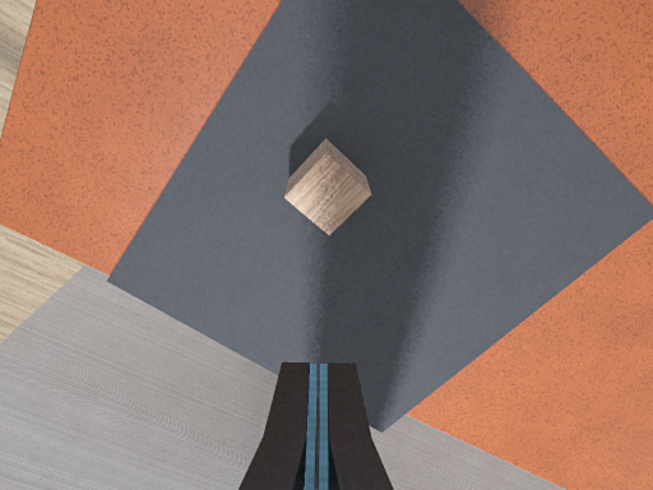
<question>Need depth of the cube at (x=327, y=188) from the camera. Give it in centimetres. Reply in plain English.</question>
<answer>Roughly 27.9 cm.</answer>
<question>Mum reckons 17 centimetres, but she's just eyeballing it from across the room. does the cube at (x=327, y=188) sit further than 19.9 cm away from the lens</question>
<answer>yes</answer>
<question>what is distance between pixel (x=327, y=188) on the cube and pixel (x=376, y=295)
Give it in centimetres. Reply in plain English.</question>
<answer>~14 cm</answer>
